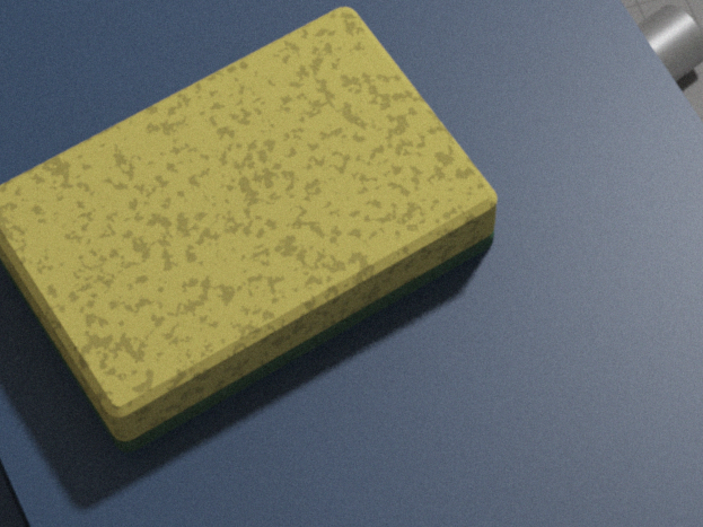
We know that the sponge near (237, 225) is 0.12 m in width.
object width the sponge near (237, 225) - 0.12 m
